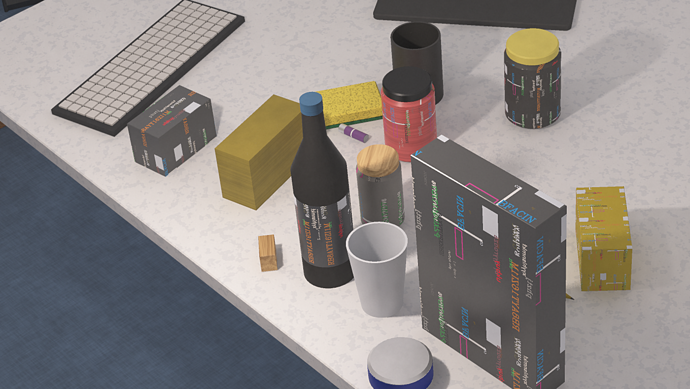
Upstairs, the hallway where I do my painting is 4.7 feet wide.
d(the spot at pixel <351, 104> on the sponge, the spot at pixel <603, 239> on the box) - 1.7 feet
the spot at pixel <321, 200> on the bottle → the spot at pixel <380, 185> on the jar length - 0.5 feet
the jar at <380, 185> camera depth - 7.5 feet
